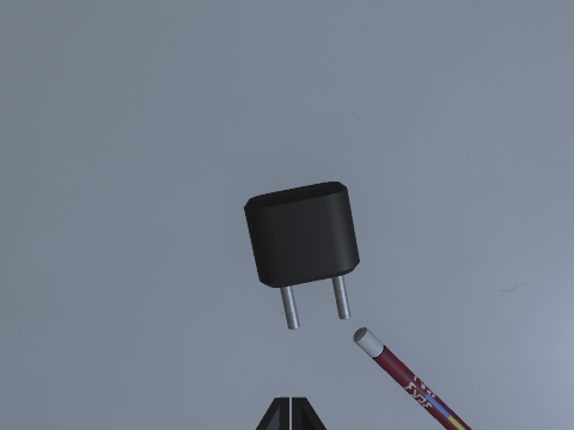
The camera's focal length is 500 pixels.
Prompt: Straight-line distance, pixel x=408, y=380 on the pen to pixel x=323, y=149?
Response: approx. 3.7 inches

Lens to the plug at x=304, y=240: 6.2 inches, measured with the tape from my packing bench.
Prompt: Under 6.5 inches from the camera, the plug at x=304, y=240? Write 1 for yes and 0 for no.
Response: 1

